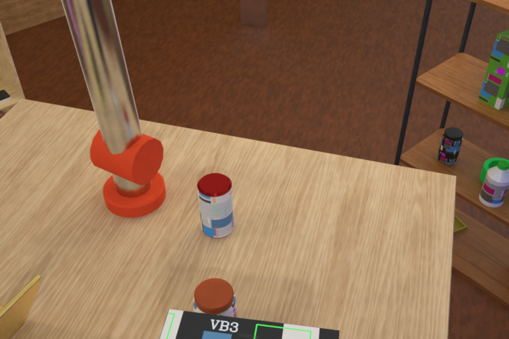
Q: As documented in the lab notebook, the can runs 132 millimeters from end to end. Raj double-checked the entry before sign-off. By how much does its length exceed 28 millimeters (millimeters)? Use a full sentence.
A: It works out to 104 millimeters.
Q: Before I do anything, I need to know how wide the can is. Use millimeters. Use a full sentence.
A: The can measures 64 millimeters across.
